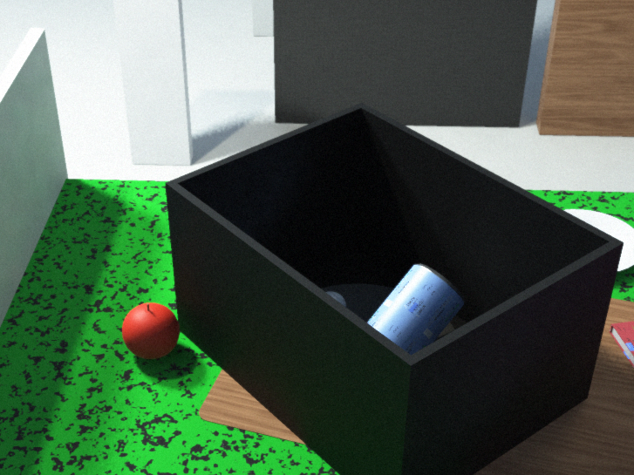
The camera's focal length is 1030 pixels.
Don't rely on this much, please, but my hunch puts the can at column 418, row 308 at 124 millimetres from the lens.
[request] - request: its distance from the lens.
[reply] 1190 millimetres.
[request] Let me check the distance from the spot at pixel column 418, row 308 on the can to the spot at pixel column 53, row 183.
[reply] 636 millimetres.
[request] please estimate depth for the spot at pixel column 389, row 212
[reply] 1358 millimetres.
